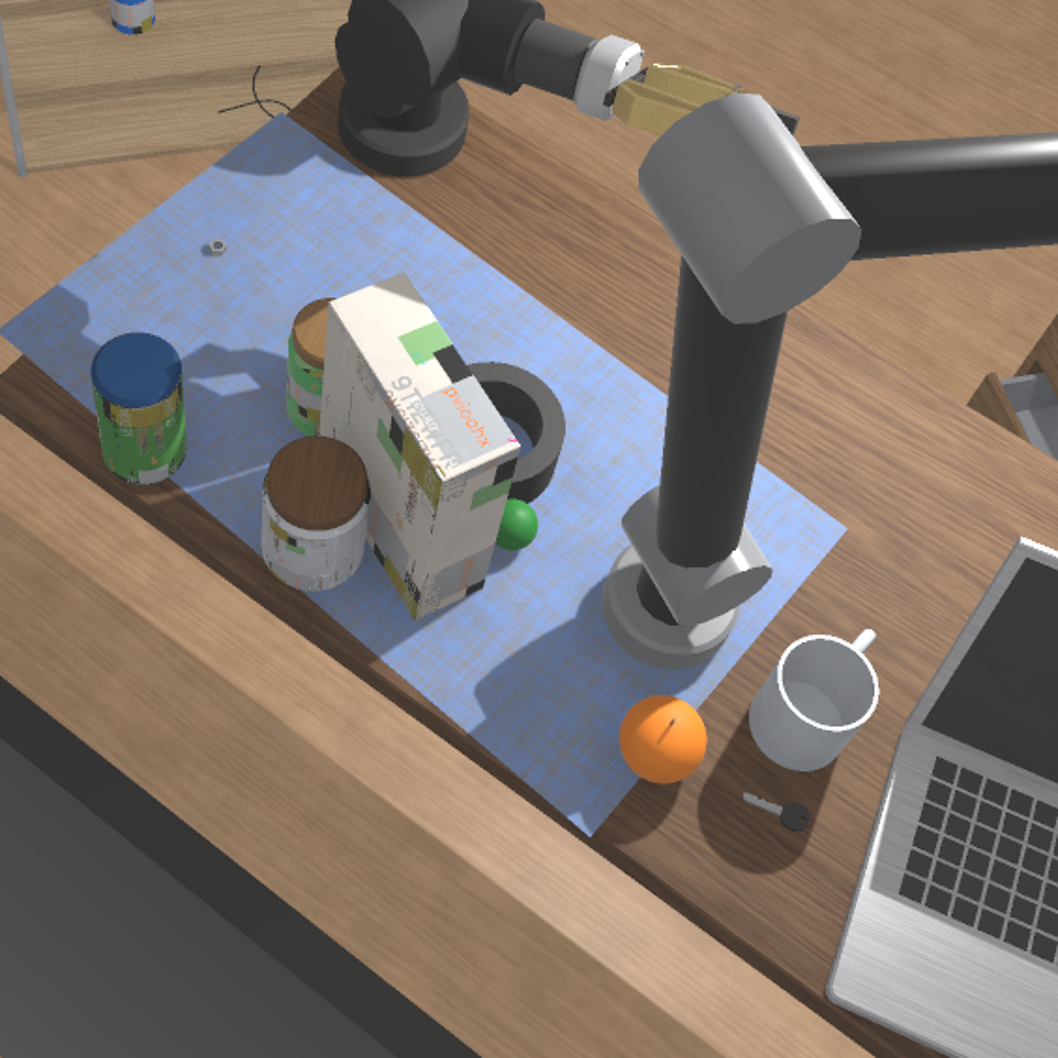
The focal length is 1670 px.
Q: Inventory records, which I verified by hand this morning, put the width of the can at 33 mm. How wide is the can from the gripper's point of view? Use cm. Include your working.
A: Actual size ≈ 3.3 cm (given)
There's nothing to calculate: the width is 3.3 cm.
